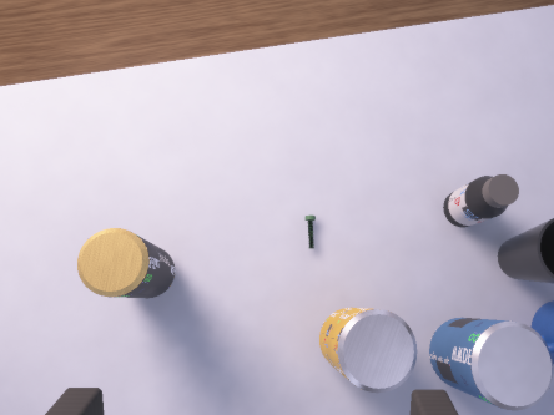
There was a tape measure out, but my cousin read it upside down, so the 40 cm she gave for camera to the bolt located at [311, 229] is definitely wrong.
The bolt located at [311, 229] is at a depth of 51 cm.
